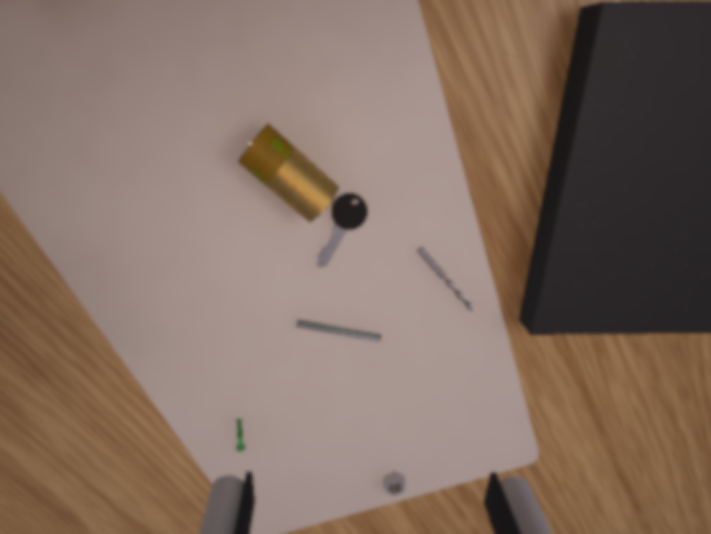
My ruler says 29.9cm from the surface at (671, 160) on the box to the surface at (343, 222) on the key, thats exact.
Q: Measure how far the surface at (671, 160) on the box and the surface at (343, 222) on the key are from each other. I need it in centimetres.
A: You said it's 29.9cm.
